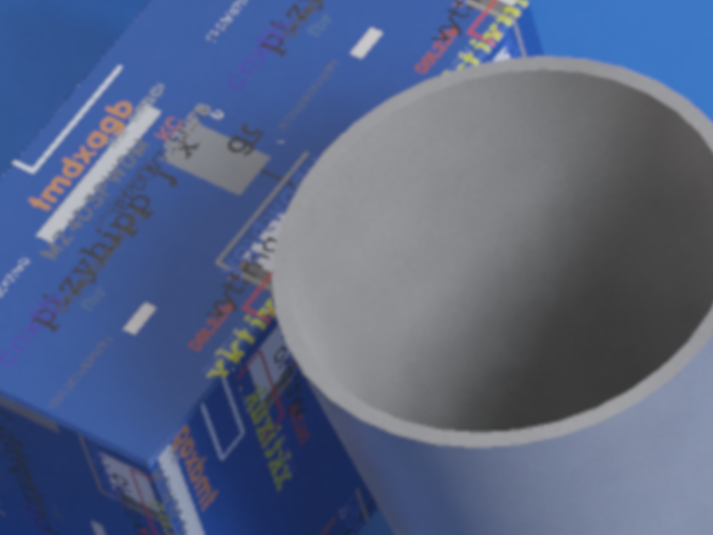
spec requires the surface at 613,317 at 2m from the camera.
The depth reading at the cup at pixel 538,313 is 1.43m.
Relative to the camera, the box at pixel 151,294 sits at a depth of 1.43m.
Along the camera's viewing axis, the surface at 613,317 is 1.43m out.
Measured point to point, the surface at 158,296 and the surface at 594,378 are 0.08m apart.
